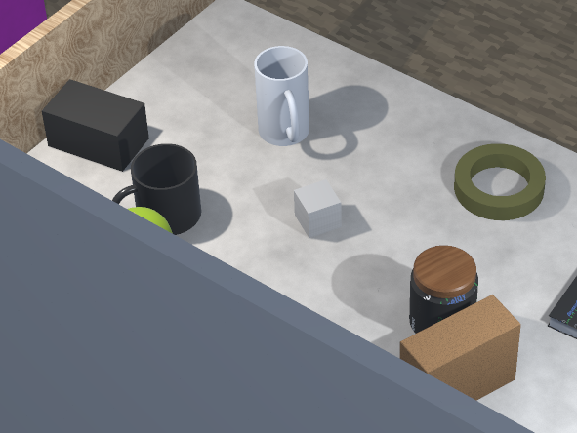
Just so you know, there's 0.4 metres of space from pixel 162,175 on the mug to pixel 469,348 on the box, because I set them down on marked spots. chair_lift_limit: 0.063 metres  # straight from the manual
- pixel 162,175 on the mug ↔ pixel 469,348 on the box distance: 0.4 metres
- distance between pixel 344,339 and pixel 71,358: 0.3 metres
